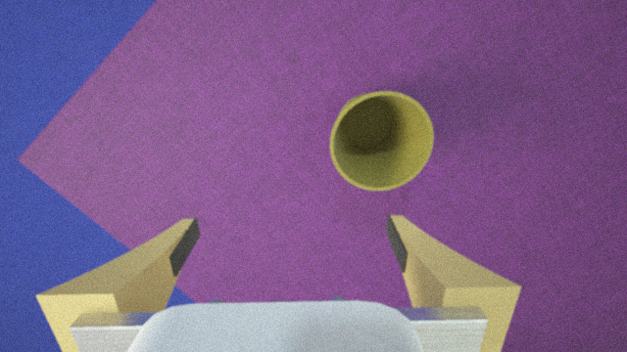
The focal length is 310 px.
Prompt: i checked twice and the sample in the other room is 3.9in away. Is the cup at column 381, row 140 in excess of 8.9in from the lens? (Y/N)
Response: Y

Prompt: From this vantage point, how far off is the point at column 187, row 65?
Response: 12.4in

